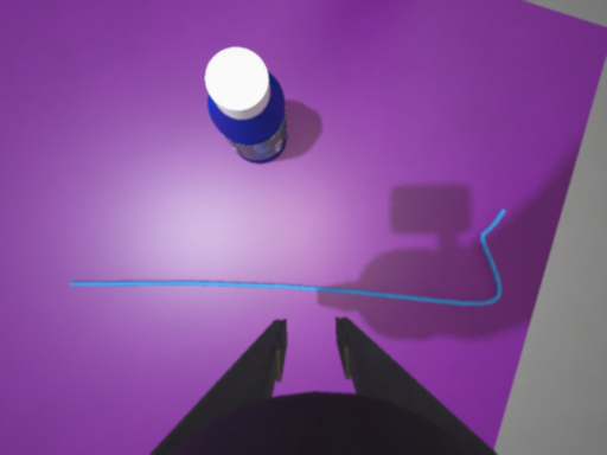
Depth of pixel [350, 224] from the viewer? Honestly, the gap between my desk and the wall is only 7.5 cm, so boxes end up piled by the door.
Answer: It's 23.6 cm away.
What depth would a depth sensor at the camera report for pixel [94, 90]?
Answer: Close to 22.8 cm.
